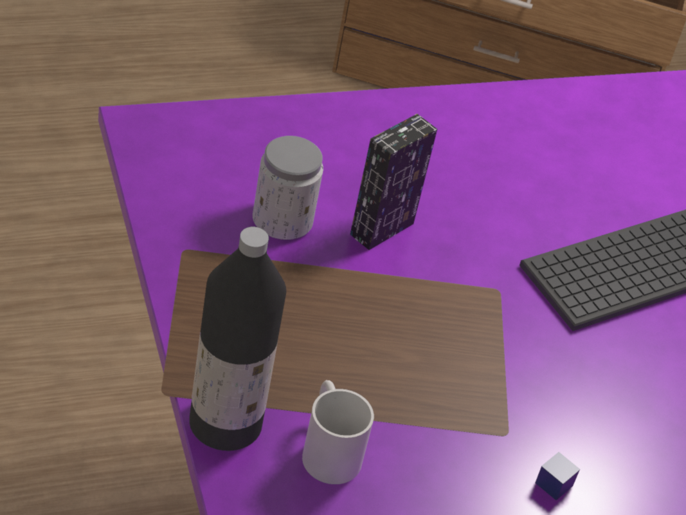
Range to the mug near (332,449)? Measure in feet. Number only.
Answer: 5.9
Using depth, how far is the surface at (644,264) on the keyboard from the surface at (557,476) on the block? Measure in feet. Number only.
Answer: 1.4
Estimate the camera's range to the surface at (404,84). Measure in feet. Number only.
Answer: 12.6
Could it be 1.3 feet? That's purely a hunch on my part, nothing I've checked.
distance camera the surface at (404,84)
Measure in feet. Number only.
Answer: 12.6
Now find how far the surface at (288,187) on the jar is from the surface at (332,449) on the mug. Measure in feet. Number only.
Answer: 1.3
